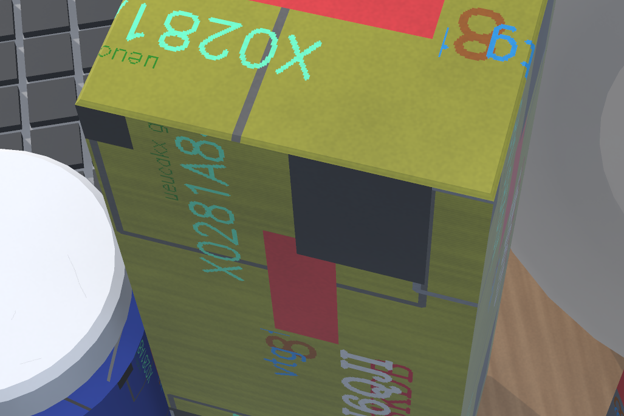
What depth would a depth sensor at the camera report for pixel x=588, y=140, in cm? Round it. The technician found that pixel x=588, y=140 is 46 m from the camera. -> It looks closer to 46 cm, so I'd double-check that 46 m.
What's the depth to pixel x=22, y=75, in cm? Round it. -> Roughly 47 cm
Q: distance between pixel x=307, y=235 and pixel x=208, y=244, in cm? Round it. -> Roughly 2 cm
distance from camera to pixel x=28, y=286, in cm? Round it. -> Roughly 31 cm
